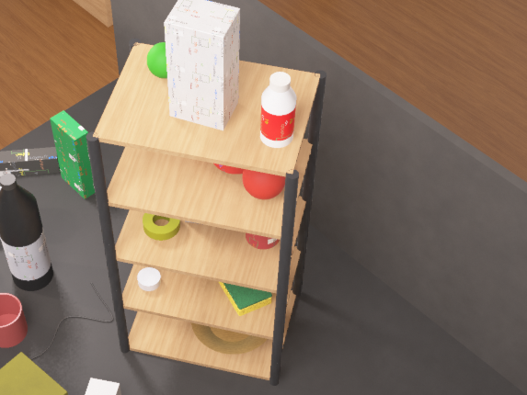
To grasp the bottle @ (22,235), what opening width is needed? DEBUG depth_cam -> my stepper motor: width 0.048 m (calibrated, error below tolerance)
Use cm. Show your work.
Distance ≈ 196.9 cm
Edges: (1, 237), (42, 226)
Span in the image = sqrt((42 - 1)^2 + (237 - 226)^2) = 42 px
Focal length ≈ 980 px
Actual span = distance * span in the image / focal length = 196.9 * 42 / 980 = 8.4 cm
